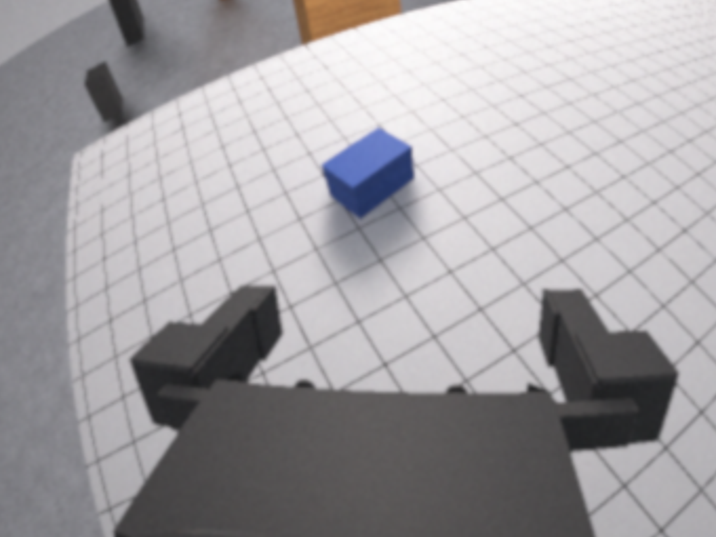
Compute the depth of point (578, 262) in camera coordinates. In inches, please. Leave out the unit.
10.3
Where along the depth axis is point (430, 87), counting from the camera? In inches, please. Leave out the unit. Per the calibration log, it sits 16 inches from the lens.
16
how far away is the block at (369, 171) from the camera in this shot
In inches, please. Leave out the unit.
11.8
